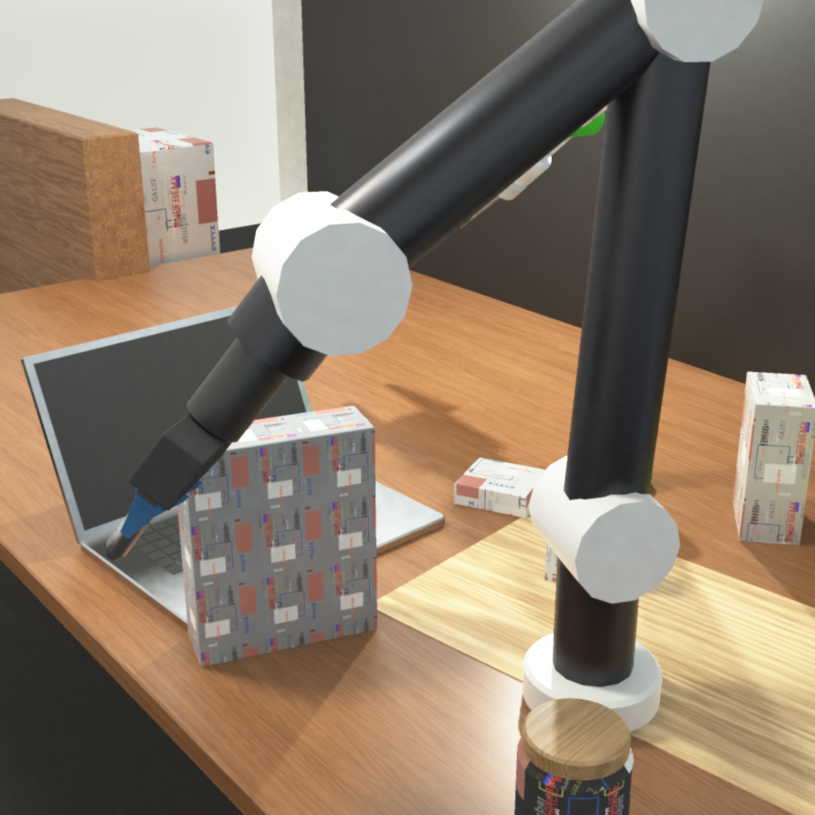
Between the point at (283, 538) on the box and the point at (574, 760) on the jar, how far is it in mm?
395
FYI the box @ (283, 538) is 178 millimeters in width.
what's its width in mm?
178
